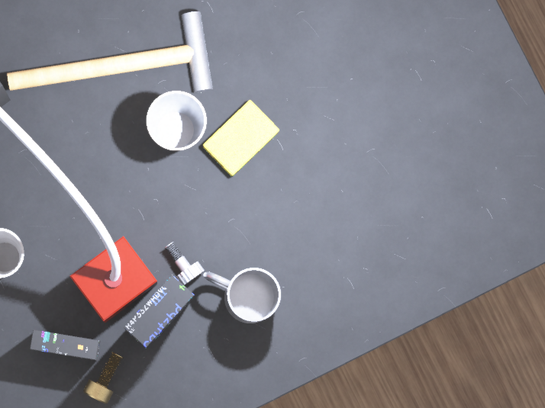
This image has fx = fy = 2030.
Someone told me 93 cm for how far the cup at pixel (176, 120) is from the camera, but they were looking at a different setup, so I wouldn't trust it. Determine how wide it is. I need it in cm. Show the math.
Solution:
Depth ≈ 277.6 cm
Endpoints: (146, 120), (205, 120)
Span in pixels = 205 - 146 = 59 px
Actual span = depth × span in pixels / focal length = 277.6 × 59 / 2030 = 8.1 cm
